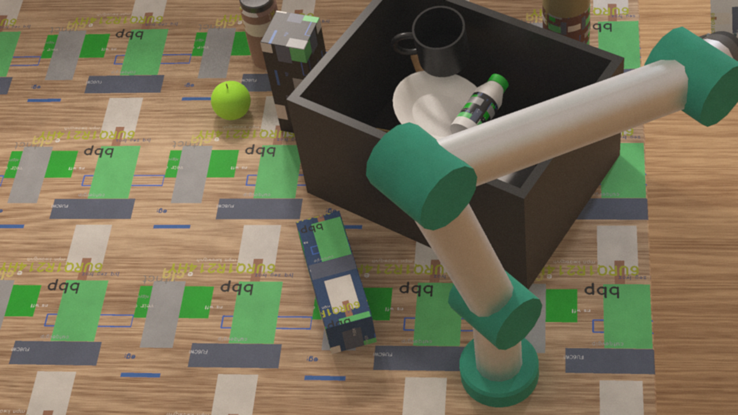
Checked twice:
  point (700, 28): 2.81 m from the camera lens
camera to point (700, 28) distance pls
The answer is 2.81 m.
